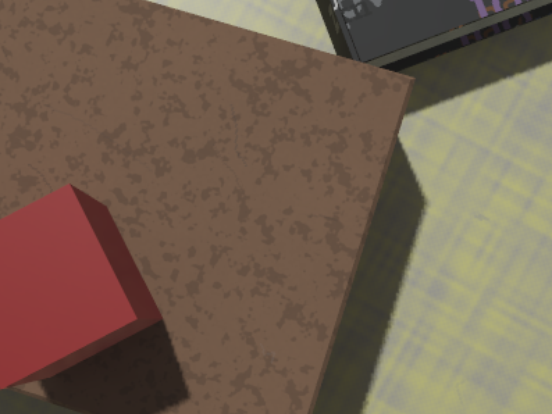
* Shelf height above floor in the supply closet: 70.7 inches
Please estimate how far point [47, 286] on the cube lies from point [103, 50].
About 1.8 inches
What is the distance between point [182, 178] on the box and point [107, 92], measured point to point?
About 0.8 inches
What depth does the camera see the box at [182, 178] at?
About 4.9 inches
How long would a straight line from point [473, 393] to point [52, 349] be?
About 3.4 inches
